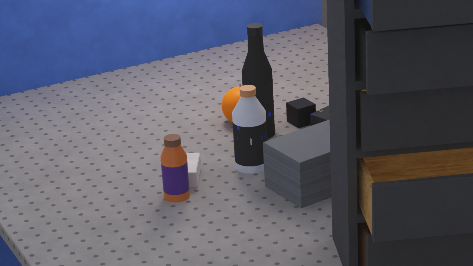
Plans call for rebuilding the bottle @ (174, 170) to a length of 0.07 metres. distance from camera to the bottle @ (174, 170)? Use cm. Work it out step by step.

Real span ≈ 12.5 cm
Edge pixels: (171, 134), (177, 201)
Span in pixels = sqrt((177 - 171)^2 + (201 - 134)^2) = 67 px
Focal length ≈ 1250 px
Depth = focal length * real span / span in pixels = 1250 * 12.5 / 67 = 233.2 cm
